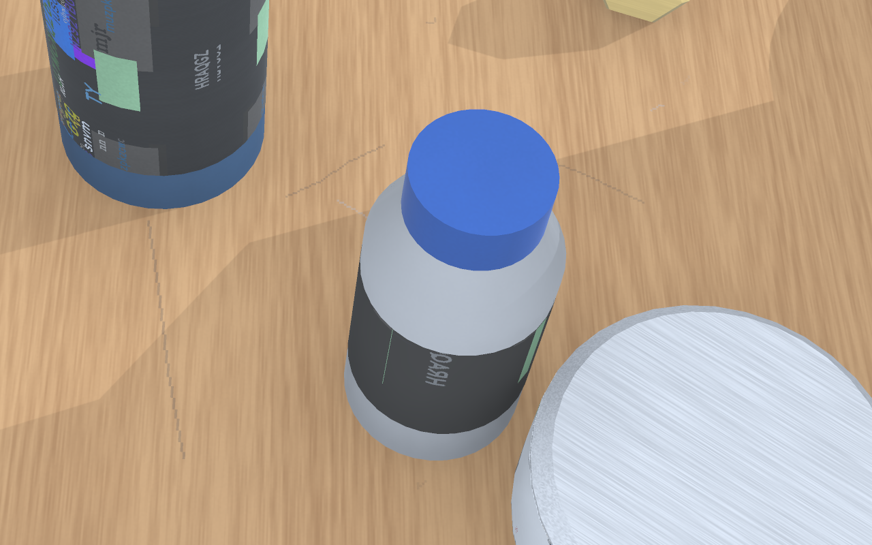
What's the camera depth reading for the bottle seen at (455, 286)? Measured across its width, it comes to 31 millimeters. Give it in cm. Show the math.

Actual span ≈ 3.1 cm (as stated)
Endpoints: (360, 253), (549, 315)
Apparent span = sqrt((549 - 360)^2 + (315 - 253)^2) = 199 px
Focal length ≈ 1550 px
Depth = focal length * actual span / apparent span = 1550 * 3.1 / 199 = 24.1 cm
